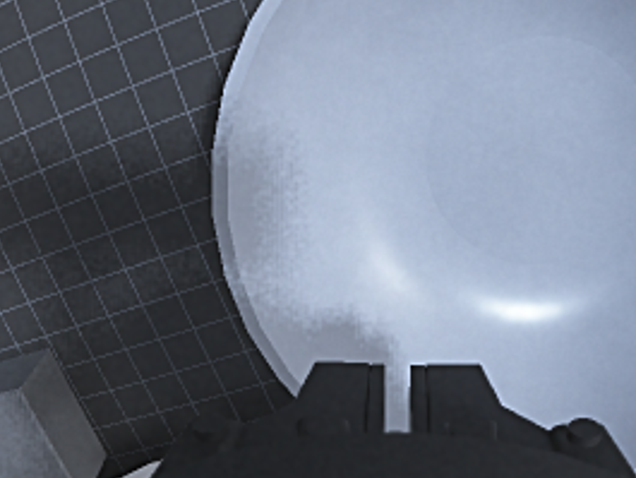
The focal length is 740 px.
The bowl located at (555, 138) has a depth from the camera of 176 mm.
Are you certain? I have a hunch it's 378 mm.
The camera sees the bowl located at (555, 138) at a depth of 176 mm.
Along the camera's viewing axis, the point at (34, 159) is 190 mm out.
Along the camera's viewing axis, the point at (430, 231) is 186 mm out.
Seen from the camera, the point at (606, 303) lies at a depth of 187 mm.
